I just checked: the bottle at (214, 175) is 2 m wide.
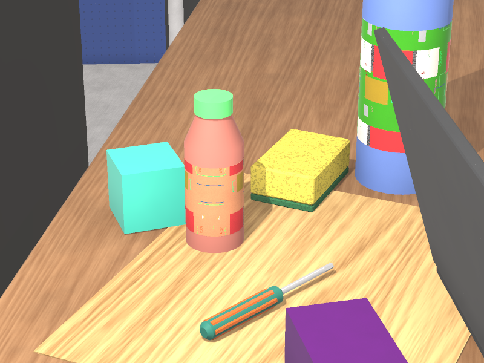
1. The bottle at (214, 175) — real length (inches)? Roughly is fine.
~5 in
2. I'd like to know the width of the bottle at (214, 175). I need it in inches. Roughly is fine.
That 2 m doesn't fit this picture. I'd estimate 2 in.
